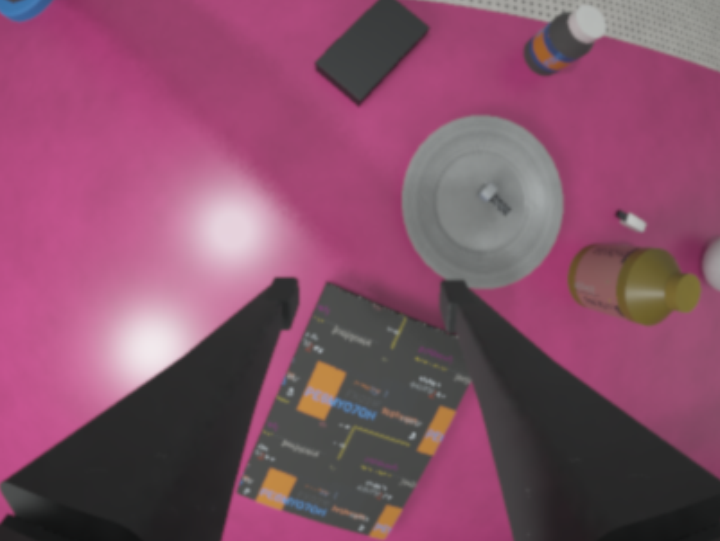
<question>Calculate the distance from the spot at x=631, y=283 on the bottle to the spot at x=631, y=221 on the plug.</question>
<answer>11.8 centimetres.</answer>
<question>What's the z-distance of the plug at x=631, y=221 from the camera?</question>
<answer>39.1 centimetres.</answer>
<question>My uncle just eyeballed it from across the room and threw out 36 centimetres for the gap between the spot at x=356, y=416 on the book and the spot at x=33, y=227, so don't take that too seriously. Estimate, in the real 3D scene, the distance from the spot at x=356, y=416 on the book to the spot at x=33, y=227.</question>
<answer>35.2 centimetres.</answer>
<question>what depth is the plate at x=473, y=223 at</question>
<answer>38.5 centimetres.</answer>
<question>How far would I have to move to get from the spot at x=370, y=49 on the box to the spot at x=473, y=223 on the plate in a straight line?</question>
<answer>17.6 centimetres.</answer>
